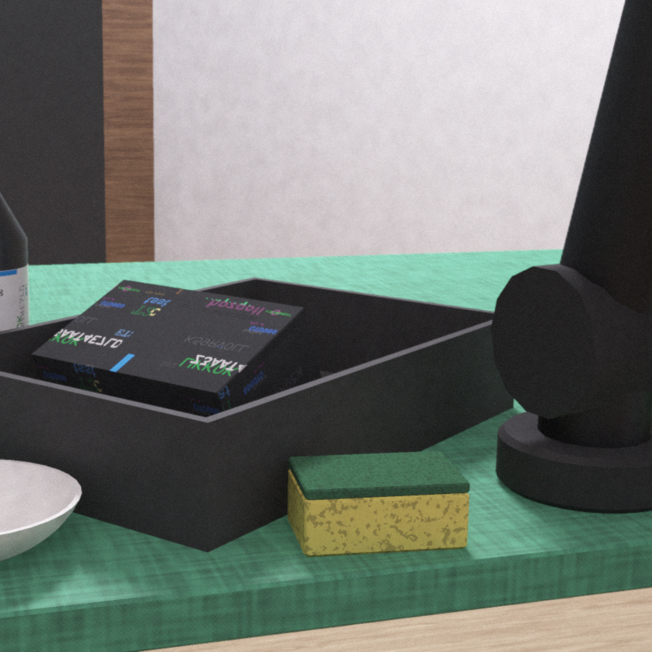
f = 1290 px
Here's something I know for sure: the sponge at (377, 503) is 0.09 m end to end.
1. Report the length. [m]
0.09
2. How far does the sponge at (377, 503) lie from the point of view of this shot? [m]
0.616
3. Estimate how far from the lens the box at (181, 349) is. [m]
0.734
